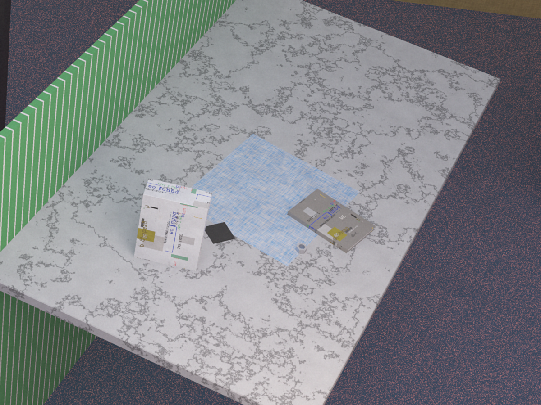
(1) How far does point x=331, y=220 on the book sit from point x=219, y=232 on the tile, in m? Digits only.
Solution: 0.31
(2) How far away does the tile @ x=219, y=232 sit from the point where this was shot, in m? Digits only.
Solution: 3.29
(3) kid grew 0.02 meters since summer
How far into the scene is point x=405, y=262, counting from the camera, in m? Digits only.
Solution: 4.68
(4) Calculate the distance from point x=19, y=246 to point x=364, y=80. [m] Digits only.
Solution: 1.28
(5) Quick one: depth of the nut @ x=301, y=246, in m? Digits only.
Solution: 3.3
